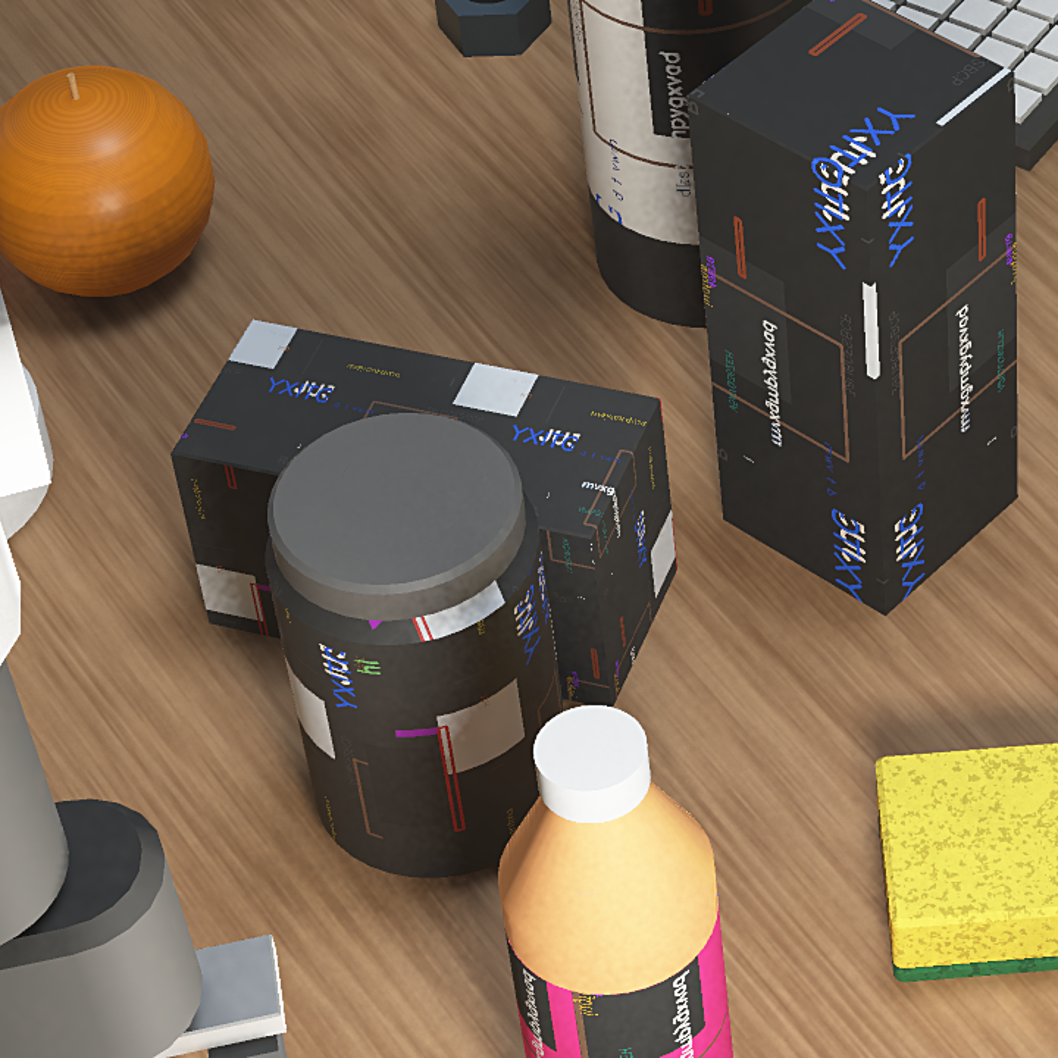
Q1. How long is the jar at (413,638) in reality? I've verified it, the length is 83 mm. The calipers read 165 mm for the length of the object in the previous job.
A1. Using the given value, 83 mm.

